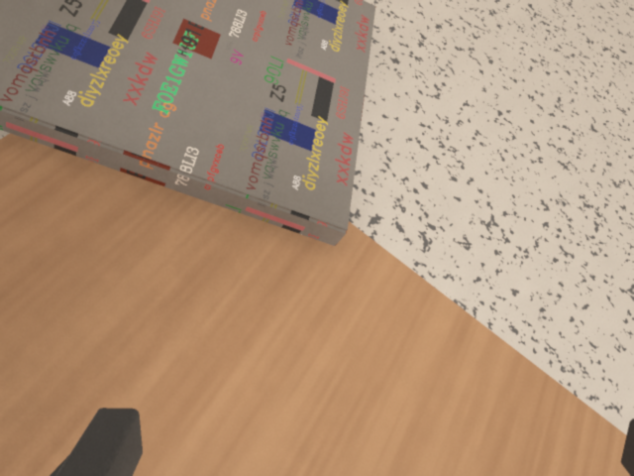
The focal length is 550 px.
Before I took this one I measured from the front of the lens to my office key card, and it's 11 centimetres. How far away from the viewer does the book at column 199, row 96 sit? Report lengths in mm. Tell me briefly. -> Somewhere near 185 mm.
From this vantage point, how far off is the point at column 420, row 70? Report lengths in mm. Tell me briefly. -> 259 mm or so.
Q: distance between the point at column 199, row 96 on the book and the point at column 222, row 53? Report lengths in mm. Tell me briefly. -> Approximately 25 mm.
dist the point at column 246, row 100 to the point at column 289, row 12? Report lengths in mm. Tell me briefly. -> Just about 57 mm.
